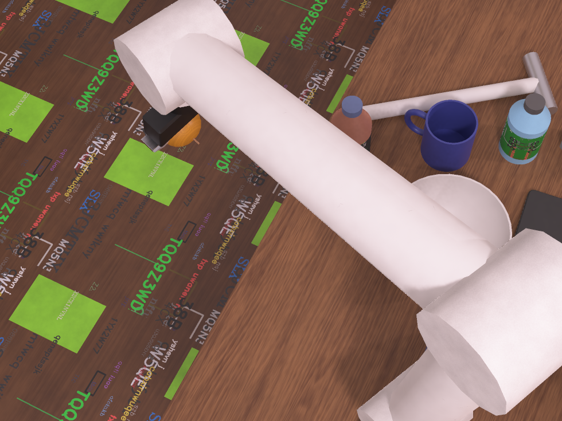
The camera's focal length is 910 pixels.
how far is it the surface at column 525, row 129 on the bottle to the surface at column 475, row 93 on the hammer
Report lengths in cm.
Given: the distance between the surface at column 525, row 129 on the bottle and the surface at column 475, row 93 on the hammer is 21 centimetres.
21 centimeters
